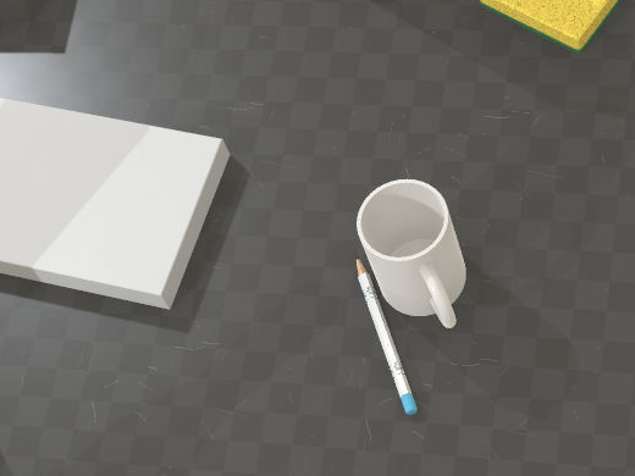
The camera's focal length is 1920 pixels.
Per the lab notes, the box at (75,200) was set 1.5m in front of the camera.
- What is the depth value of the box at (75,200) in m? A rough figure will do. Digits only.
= 1.5
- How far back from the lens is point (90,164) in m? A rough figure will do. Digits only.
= 1.5
